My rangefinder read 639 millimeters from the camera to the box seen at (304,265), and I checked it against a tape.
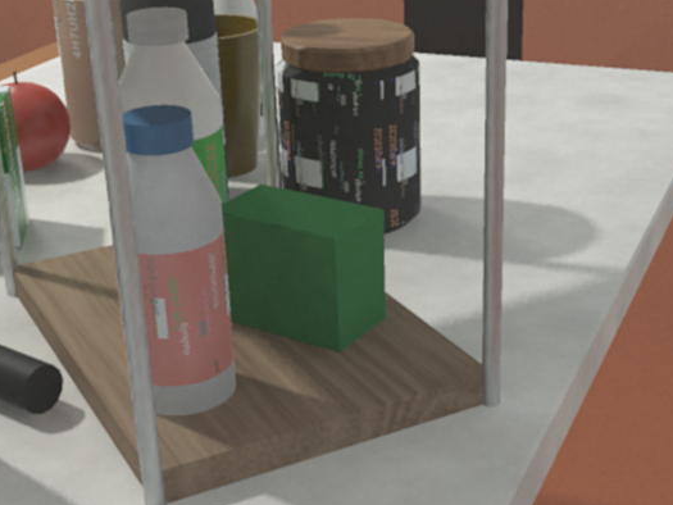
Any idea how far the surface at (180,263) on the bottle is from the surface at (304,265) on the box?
92 millimeters
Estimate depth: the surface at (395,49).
793 millimeters
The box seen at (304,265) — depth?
639 millimeters
